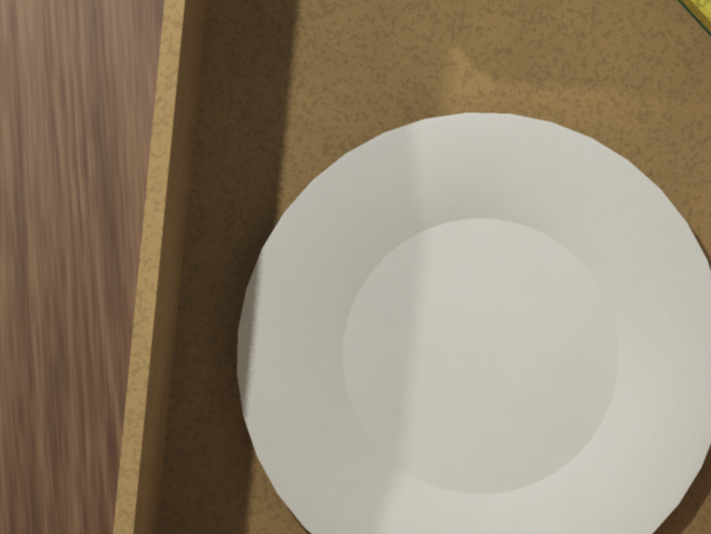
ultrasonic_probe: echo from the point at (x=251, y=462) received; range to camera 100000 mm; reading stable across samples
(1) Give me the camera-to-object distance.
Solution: Roughly 1009 mm. The 100000 mm figure must have the wrong number or unit.
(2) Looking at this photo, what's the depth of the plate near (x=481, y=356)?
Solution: 1004 mm
